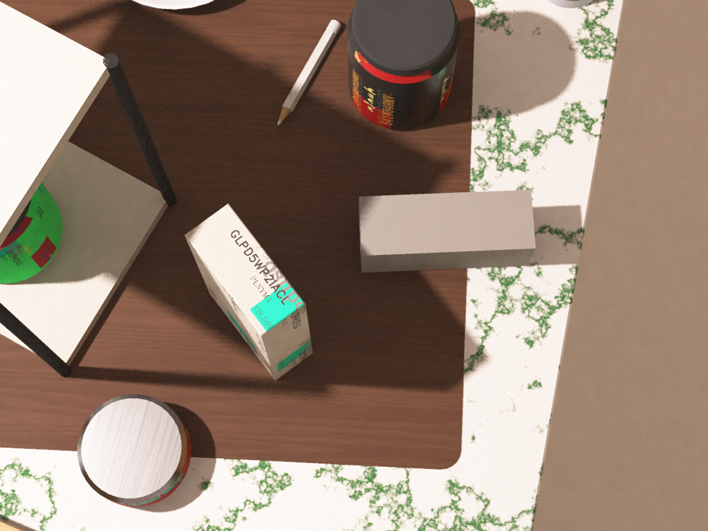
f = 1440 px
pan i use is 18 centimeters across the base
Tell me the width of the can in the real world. Looks like 8 centimeters.
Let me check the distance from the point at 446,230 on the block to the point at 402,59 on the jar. 14 centimeters
